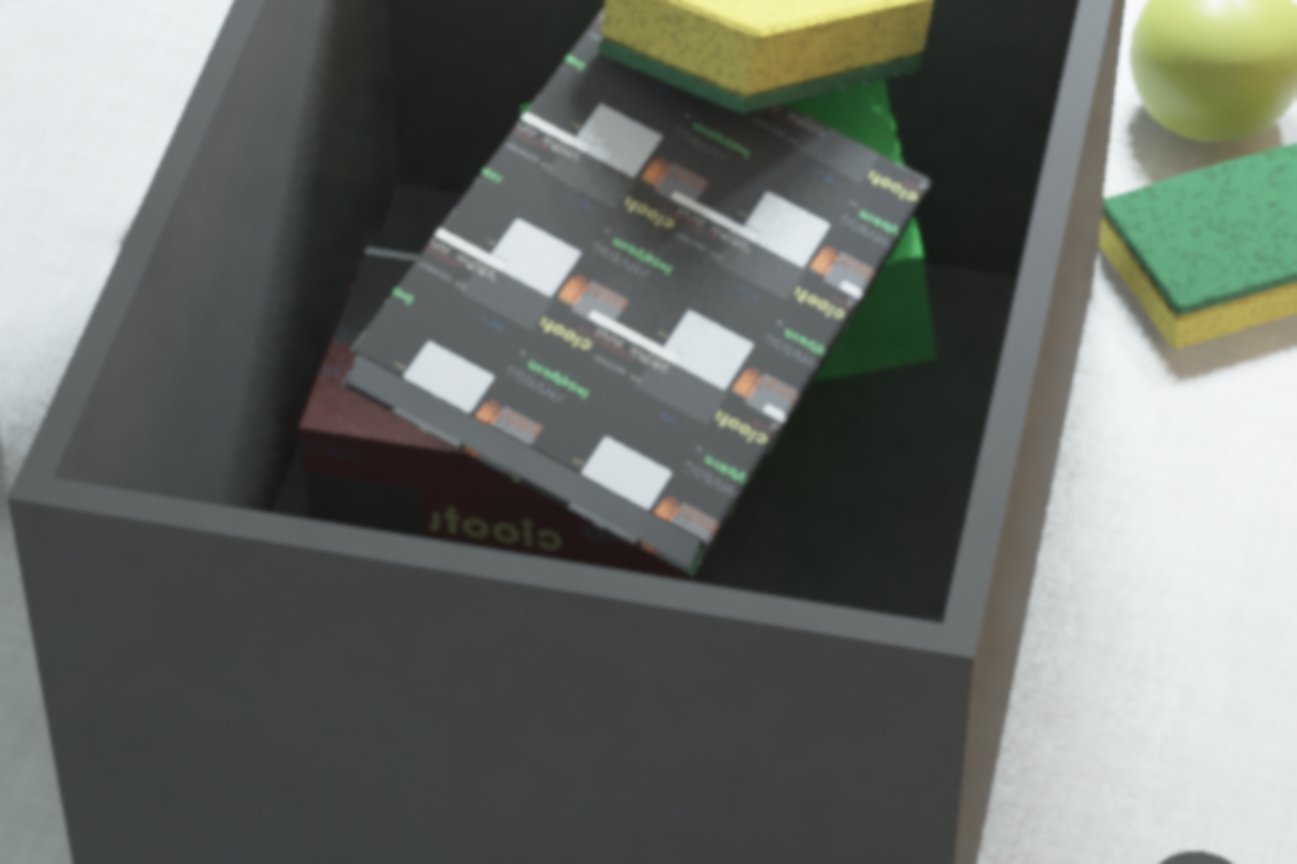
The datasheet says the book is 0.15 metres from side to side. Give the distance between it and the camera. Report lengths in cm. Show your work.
Physical size: about 15.0 cm (as stated)
Edge pixels: (474, 184), (806, 388)
Size in pixels = sqrt((806 - 474)^2 + (388 - 184)^2) = 390 px
Focal length: about 3850 px
Distance = focal length * physical size / size in pixels = 3850 * 15.0 / 390 = 148.1 cm
